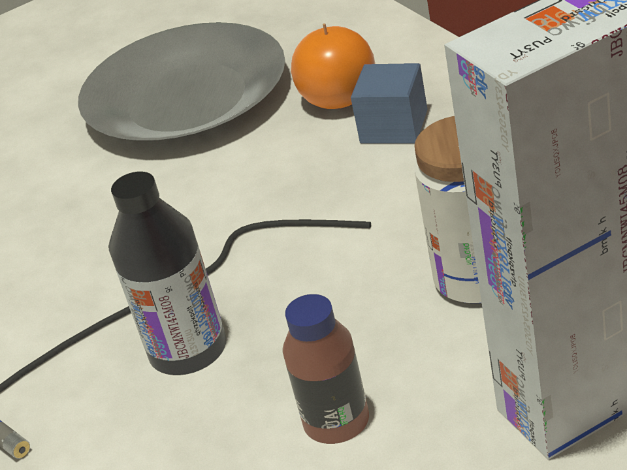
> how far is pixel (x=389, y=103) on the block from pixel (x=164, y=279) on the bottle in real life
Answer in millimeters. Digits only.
295
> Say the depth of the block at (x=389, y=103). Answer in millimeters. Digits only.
1116
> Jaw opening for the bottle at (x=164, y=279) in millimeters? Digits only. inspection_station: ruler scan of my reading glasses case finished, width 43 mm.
58
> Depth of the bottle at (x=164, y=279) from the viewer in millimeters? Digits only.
914
